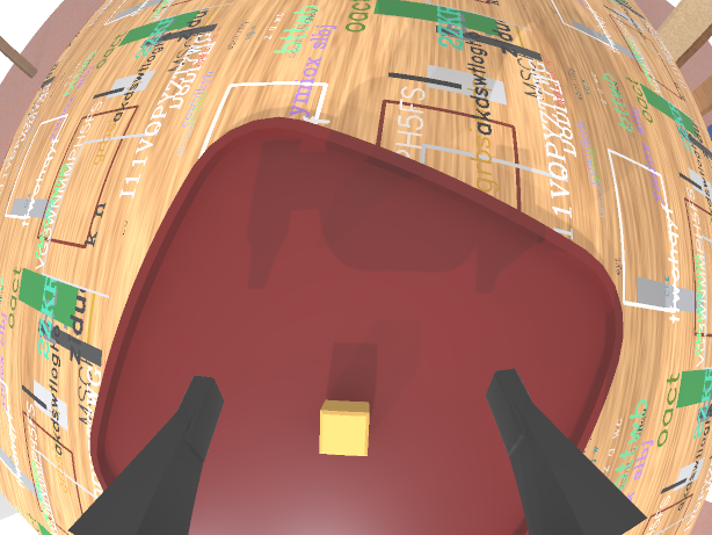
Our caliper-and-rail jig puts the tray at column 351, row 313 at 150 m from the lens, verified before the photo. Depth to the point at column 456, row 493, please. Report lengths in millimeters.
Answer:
131 mm
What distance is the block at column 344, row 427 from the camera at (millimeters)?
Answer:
120 mm
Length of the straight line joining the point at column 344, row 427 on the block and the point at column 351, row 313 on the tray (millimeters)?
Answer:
55 mm
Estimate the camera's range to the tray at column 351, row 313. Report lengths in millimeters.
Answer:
That 150 m doesn't fit this picture. I'd estimate 151 mm.
